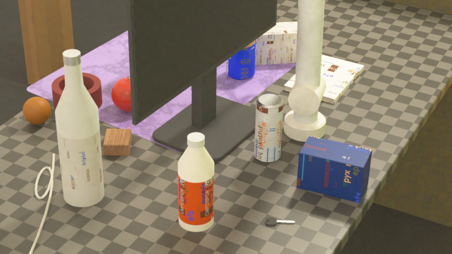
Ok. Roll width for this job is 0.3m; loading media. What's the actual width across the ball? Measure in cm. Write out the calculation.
Distance ≈ 182.9 cm
Endpoints: (22, 110), (50, 110)
Apparent size = 50 - 22 = 28 px
Focal length ≈ 870 px
Actual size = distance × apparent size / focal length = 182.9 × 28 / 870 = 5.9 cm
